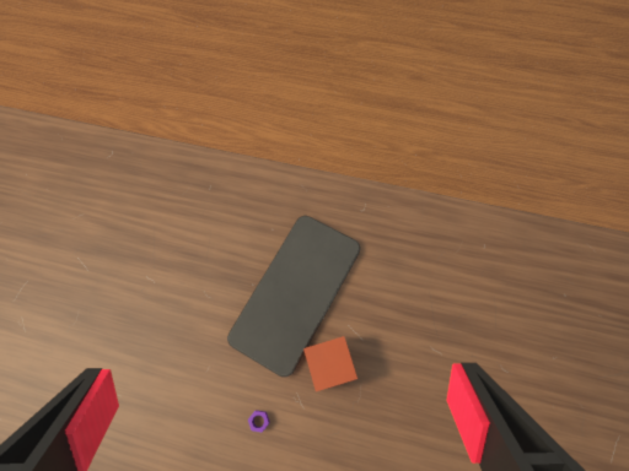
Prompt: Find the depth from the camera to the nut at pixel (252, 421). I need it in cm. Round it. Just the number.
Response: 38

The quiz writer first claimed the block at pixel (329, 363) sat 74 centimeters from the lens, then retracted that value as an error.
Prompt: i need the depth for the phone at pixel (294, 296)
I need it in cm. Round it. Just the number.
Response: 41

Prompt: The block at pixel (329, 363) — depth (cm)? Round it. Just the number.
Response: 37

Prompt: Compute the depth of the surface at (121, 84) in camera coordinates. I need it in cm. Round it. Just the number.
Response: 140

